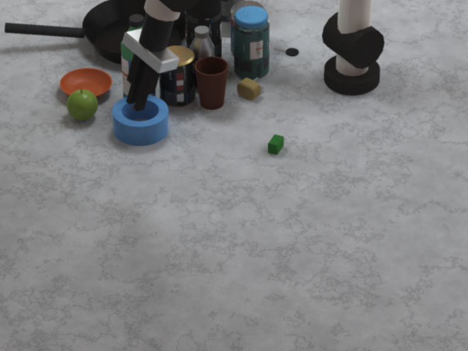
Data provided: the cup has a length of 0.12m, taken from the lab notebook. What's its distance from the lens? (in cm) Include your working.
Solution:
Actual size = 12.0 cm (from the question)
Edge pixels: (211, 56), (211, 109)
Size in pixels = 109 - 56 = 53 px
Focal length ~ 1940 px
Distance = focal length * actual size / size in pixels = 1940 * 12.0 / 53 = 439.2 cm
